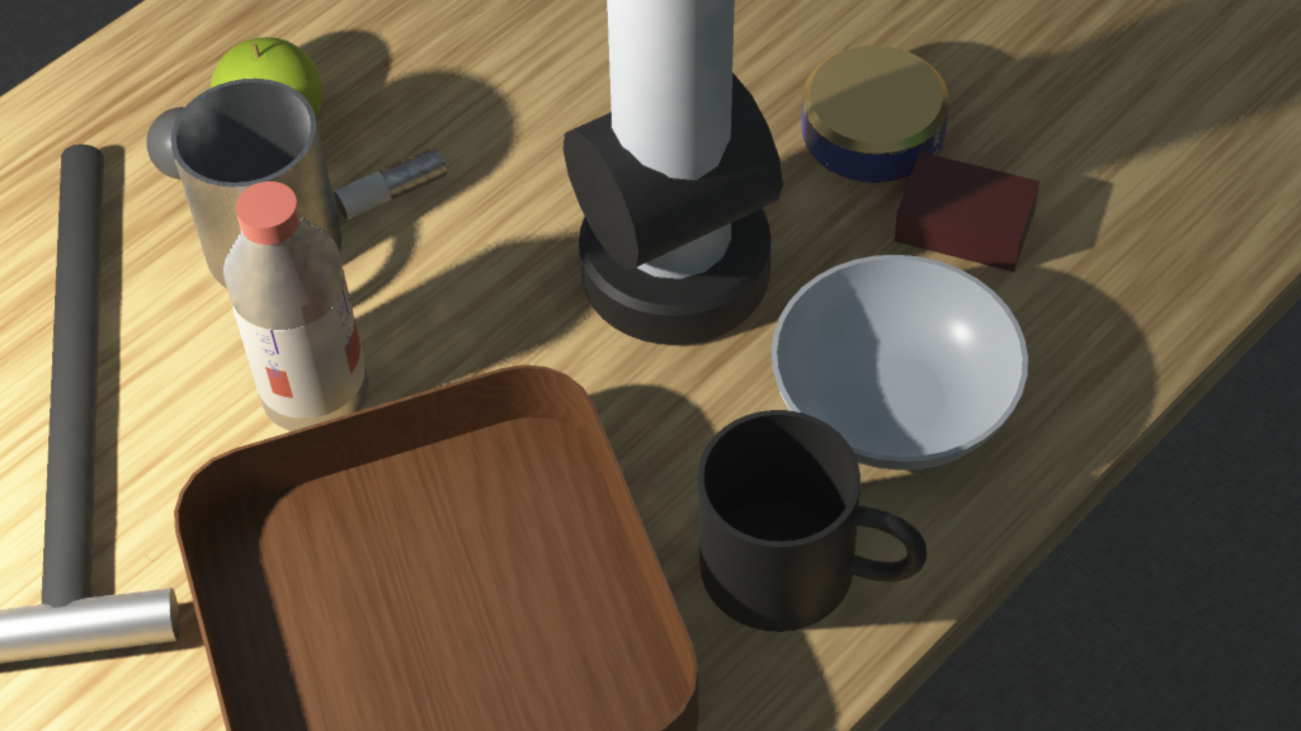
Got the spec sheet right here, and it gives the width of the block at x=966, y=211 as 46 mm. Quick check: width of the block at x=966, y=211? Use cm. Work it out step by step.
True span = 4.6 cm (given)
There's nothing to calculate: the width is 4.6 cm.
